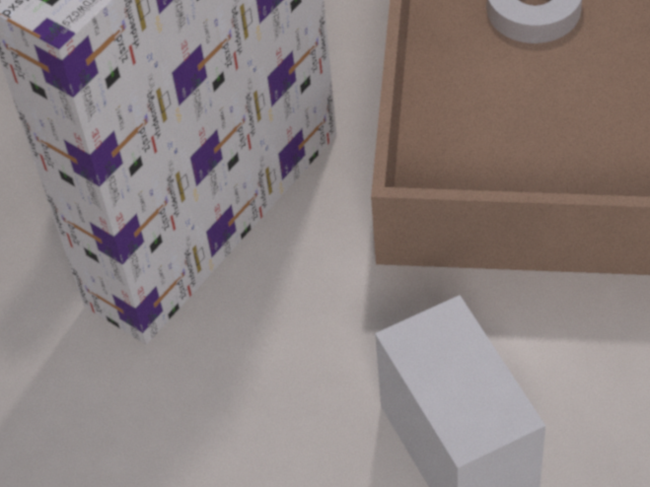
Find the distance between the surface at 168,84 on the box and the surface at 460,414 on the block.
Around 25.1 cm
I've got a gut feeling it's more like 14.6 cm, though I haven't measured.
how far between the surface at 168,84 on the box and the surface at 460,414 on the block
Around 25.1 cm
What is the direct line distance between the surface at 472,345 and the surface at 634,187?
Around 22.7 cm
